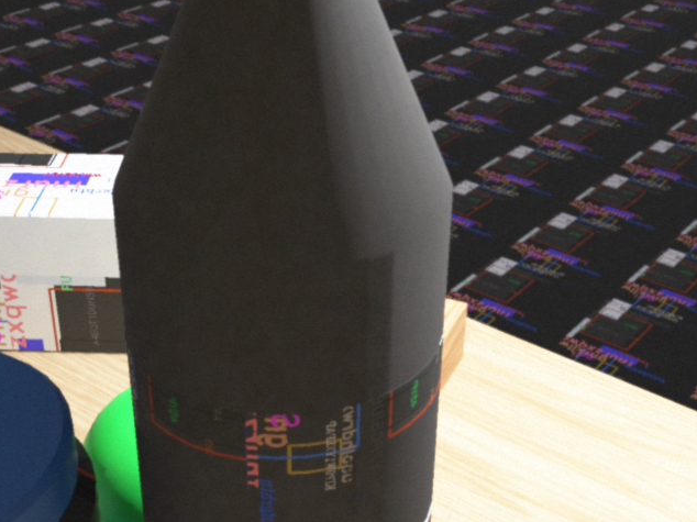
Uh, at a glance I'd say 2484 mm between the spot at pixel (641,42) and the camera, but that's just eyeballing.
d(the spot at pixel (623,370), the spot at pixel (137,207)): 1402 mm
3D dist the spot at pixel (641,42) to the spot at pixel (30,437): 2649 mm
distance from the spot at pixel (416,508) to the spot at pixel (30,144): 508 mm
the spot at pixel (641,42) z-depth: 2726 mm
